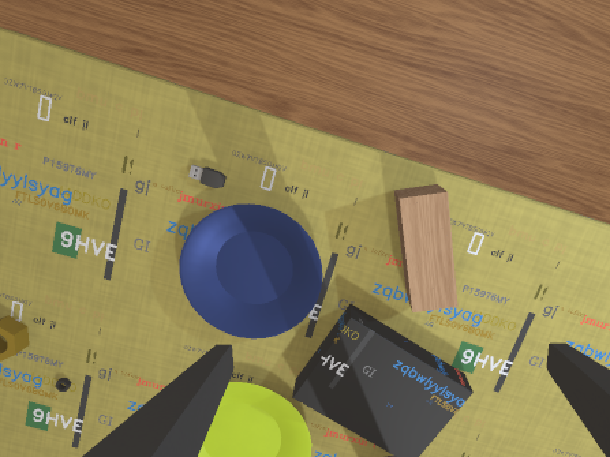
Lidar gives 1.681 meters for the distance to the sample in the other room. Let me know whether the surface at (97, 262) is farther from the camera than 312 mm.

yes

